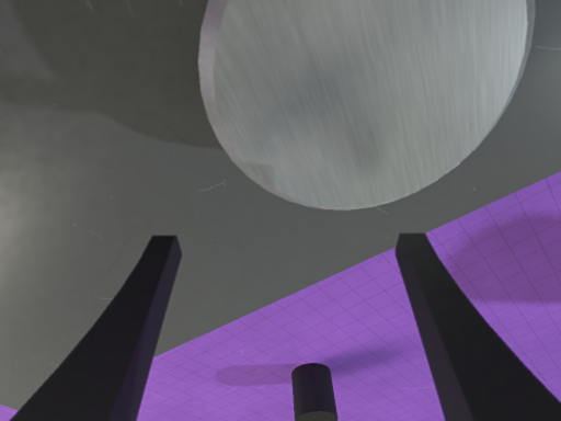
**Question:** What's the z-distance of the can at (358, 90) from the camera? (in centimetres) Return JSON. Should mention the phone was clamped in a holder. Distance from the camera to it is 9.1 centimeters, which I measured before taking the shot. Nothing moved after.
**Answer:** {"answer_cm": 9.1}

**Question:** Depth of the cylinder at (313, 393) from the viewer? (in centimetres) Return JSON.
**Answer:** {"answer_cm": 22.7}

